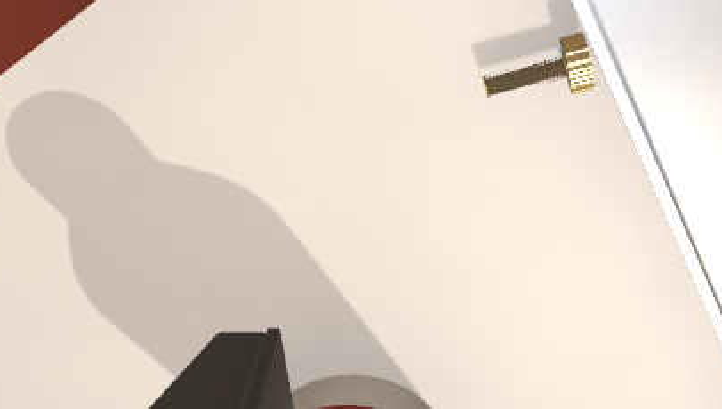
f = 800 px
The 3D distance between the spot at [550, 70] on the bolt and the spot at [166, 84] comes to 10.1 cm.
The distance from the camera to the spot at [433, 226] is 23.8 cm.
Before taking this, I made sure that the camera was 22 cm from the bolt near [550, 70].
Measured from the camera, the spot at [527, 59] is 22.9 cm away.
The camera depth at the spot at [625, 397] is 28.8 cm.
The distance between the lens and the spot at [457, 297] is 27.2 cm.
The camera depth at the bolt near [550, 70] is 22 cm.
